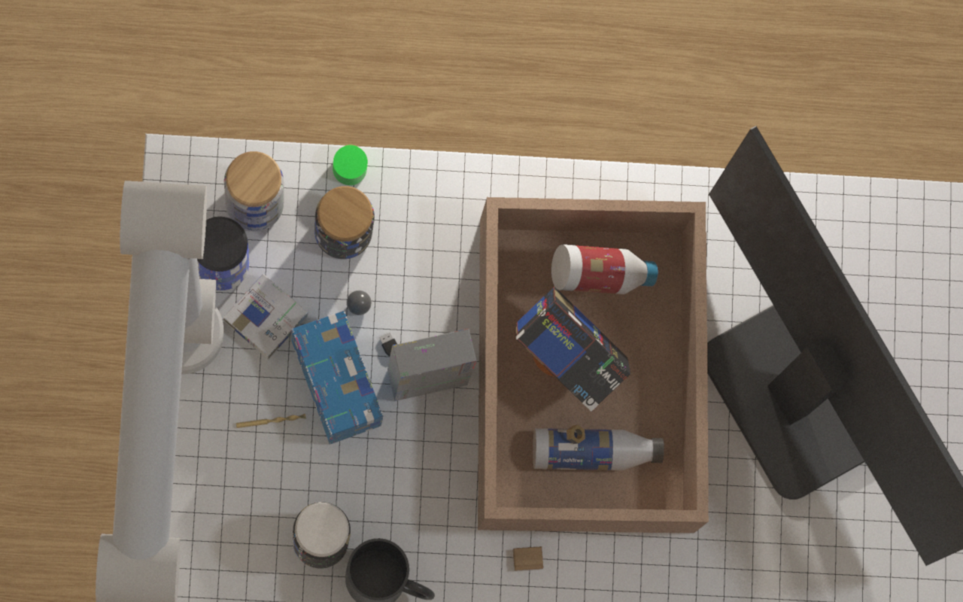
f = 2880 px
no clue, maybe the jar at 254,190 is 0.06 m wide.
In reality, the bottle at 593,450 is 0.05 m wide.
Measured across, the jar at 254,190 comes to 0.07 m.
